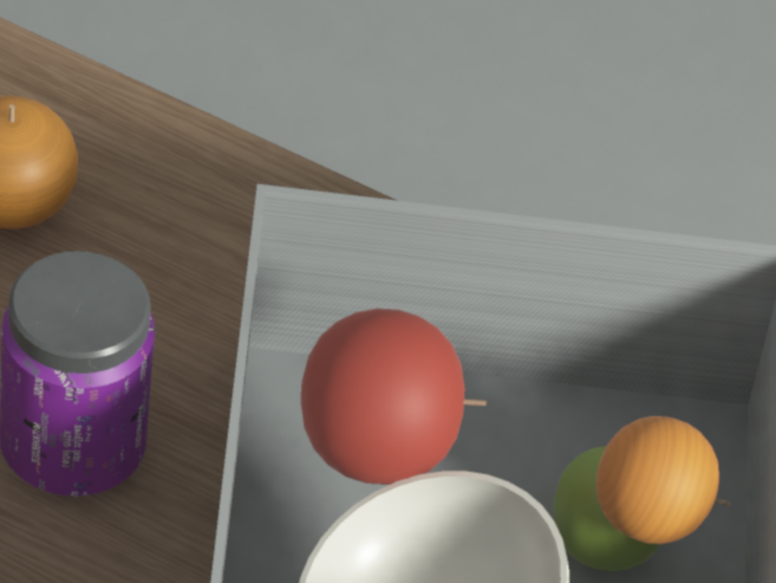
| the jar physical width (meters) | 0.07 |
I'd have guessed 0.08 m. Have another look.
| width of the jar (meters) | 0.07 |
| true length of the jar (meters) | 0.12 |
